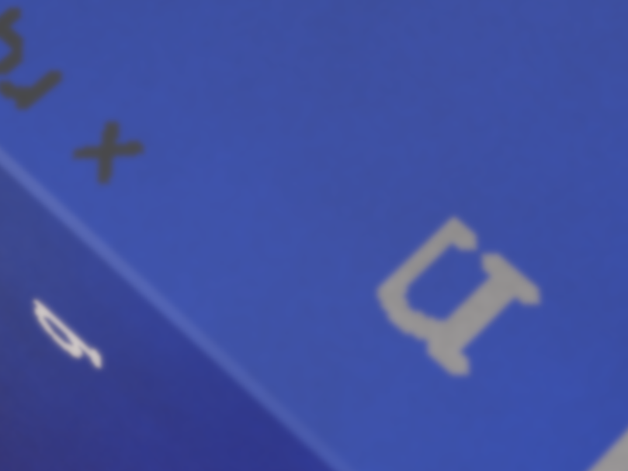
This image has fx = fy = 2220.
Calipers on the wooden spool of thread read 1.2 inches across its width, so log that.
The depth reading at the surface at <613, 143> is 7.3 inches.
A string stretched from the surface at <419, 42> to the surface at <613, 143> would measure 0.7 inches.
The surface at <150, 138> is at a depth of 7.2 inches.
